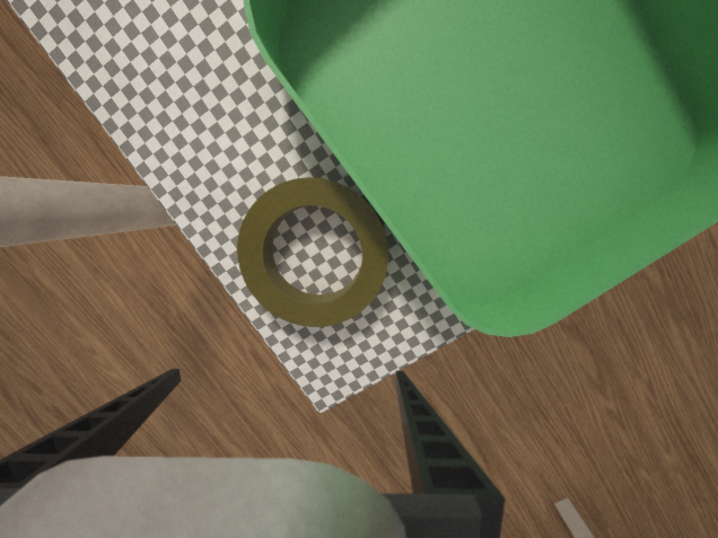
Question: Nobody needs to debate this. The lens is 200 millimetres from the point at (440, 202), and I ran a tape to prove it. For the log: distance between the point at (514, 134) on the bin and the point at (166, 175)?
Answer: 232 millimetres

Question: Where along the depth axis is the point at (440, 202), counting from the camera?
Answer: 200 millimetres

